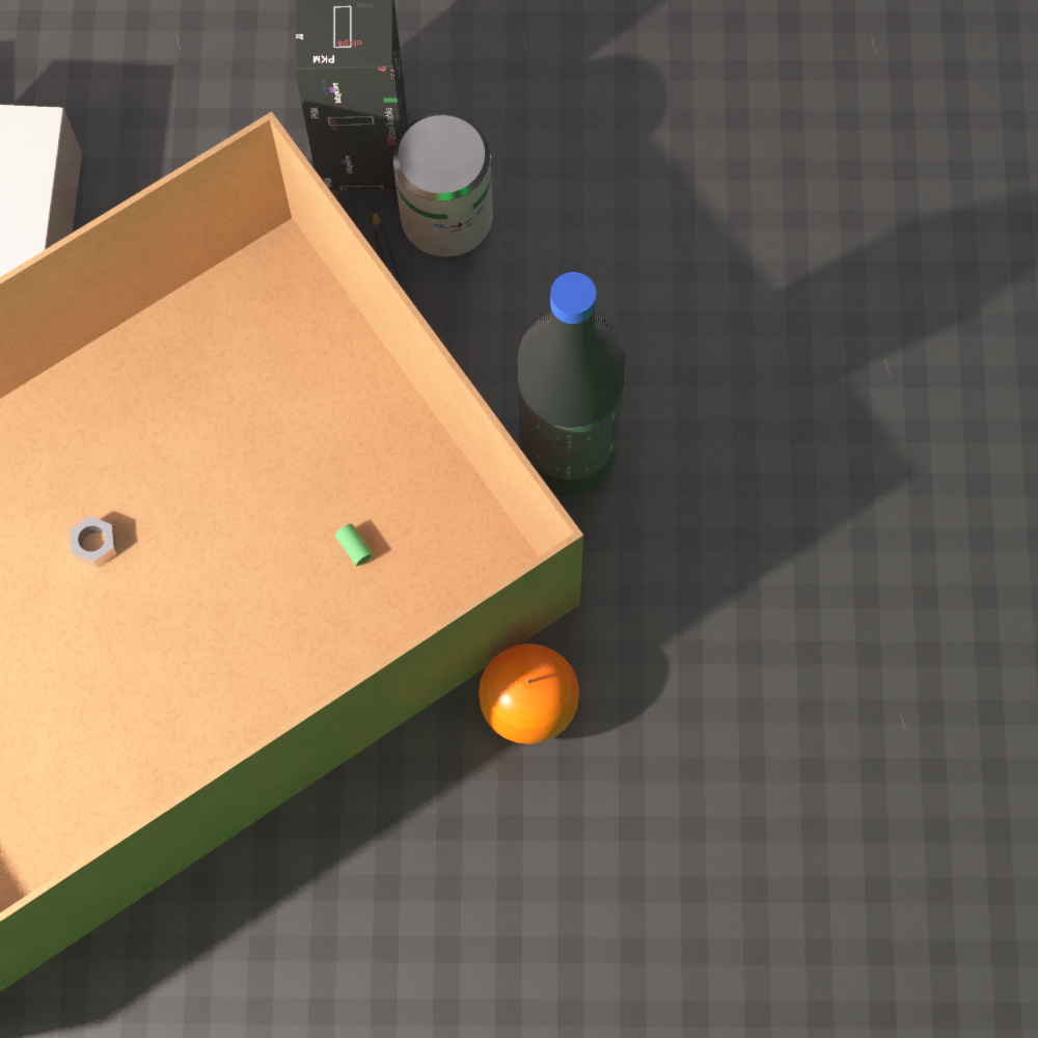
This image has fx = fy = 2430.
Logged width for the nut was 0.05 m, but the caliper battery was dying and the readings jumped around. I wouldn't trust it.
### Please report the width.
Around 0.03 m.

